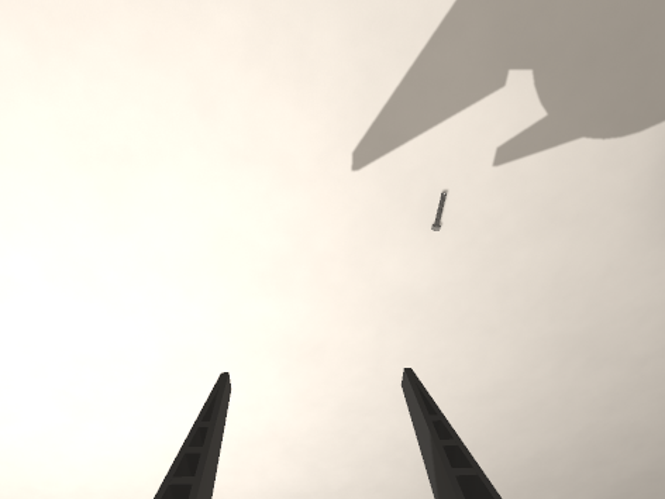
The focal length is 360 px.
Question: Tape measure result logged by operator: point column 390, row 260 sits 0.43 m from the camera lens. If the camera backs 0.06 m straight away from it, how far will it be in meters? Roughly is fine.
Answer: 0.49 m

